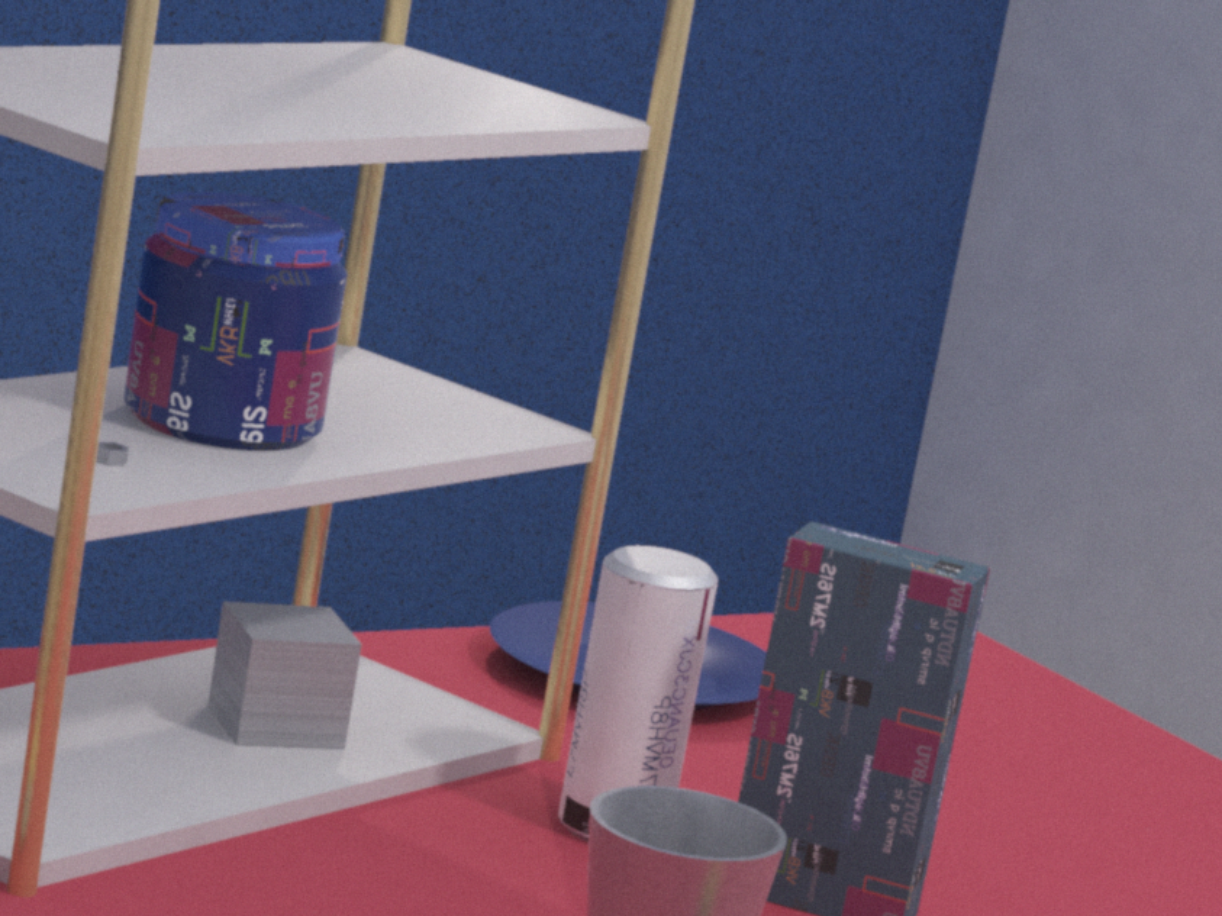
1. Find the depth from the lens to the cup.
1.55 m
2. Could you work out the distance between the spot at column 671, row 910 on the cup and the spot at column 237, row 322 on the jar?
0.34 m
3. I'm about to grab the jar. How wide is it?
0.09 m
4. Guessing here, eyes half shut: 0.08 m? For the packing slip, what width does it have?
0.09 m
